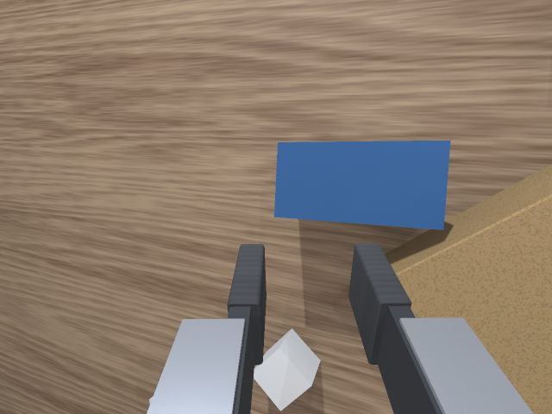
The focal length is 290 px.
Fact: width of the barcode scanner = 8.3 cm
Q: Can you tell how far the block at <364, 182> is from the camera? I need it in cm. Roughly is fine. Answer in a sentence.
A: The camera is separated from the block at <364, 182> by 14 cm.
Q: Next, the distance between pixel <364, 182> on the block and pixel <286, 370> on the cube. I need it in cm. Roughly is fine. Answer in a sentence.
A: Going straight from pixel <364, 182> on the block to pixel <286, 370> on the cube covers 12 cm.
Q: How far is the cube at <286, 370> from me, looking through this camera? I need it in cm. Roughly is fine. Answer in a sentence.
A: The cube at <286, 370> sits 18 cm from the camera.
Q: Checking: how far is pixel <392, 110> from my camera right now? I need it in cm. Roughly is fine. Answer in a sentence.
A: The z-distance from the camera to pixel <392, 110> is 18 cm.
